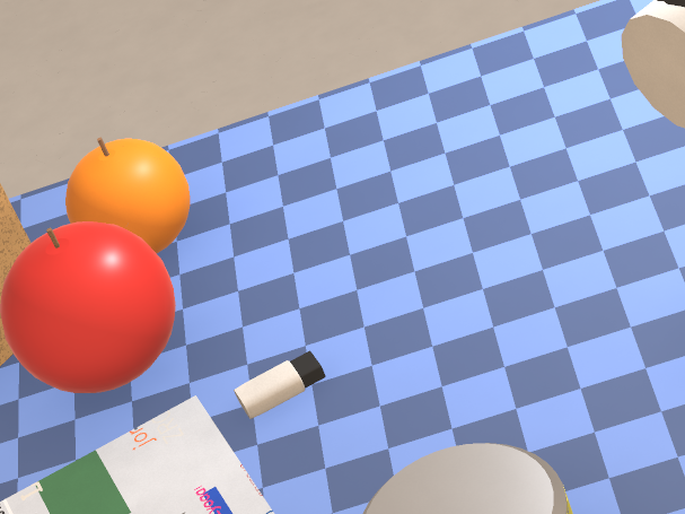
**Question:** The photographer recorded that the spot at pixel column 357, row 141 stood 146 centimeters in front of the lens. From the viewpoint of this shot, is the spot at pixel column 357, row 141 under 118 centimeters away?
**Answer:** no

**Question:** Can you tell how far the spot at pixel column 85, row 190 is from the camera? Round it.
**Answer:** 139 centimeters

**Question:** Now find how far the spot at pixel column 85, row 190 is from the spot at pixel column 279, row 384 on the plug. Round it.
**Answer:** 22 centimeters

